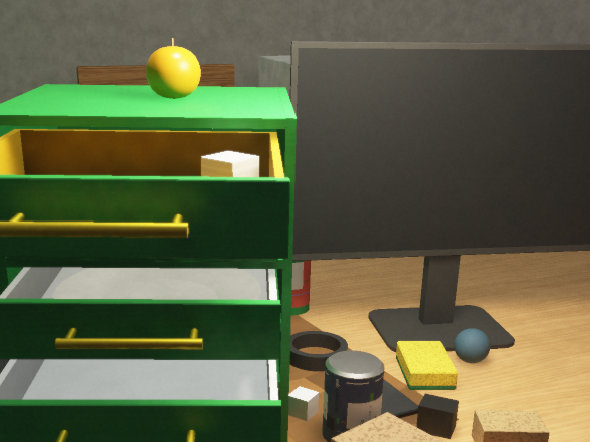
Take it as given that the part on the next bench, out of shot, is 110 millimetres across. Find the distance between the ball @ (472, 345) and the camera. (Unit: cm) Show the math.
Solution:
Real size ≈ 5.5 cm
Edges: (454, 345), (490, 345)
Size in the image = 490 - 454 = 36 px
Focal length ≈ 760 px
Distance = focal length × real size / size in the image = 760 × 5.5 / 36 = 116.1 cm
